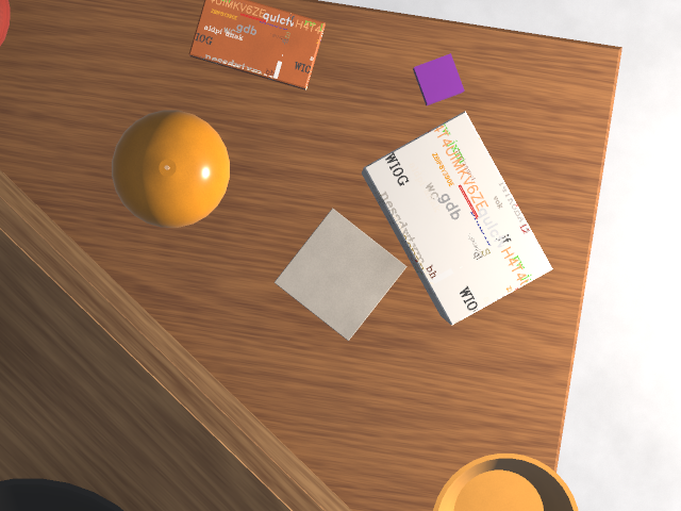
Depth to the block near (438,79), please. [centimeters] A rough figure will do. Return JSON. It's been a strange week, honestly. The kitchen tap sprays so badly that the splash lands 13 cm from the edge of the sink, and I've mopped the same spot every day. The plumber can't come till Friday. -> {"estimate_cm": 170}
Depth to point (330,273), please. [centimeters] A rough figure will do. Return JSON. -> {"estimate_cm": 167}
